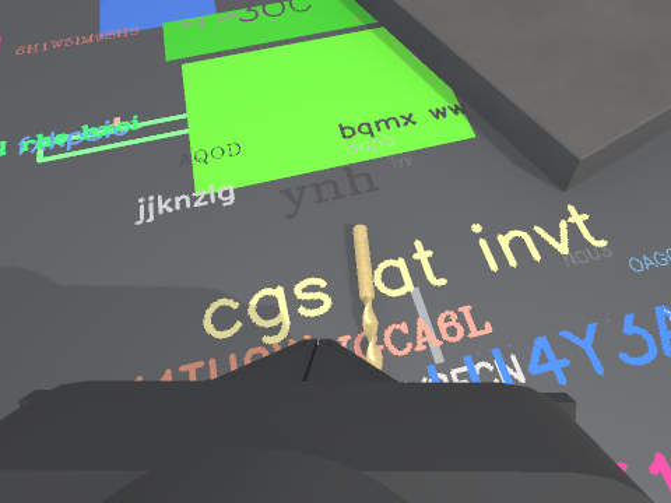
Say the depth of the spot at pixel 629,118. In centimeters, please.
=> about 20.9 cm
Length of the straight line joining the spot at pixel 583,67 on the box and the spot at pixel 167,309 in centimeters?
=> about 20.6 cm
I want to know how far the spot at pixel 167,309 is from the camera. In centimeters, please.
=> about 20.2 cm
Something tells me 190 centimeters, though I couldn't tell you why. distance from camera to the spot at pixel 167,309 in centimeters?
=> about 20.2 cm
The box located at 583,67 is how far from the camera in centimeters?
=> about 22.6 cm
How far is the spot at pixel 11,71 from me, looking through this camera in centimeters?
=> about 28.3 cm
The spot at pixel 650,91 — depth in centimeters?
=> about 21.6 cm
